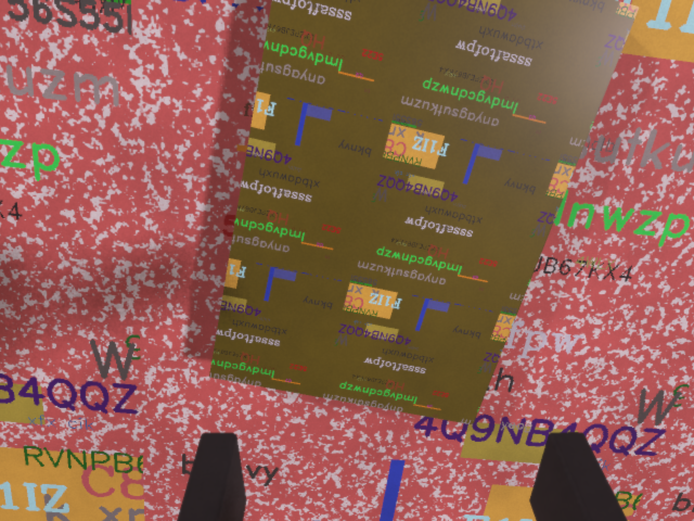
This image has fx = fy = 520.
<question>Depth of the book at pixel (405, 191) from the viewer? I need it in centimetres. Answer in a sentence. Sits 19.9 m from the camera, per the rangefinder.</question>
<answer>19.9 m can't be right. It looks like about 19.9 cm.</answer>
